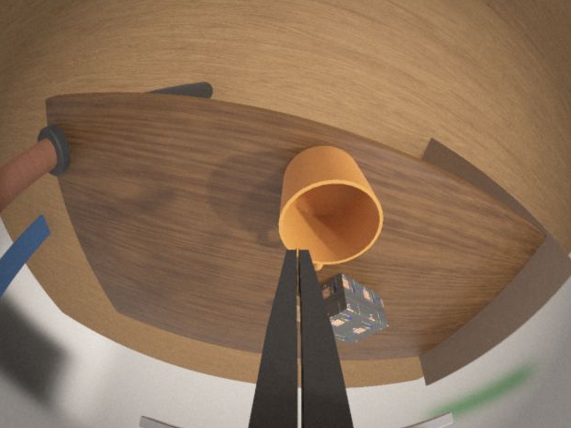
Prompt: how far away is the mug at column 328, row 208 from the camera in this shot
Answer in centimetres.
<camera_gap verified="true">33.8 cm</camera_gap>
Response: 33.8 cm.

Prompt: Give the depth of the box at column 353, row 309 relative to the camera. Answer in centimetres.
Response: Depth: 36.8 cm.

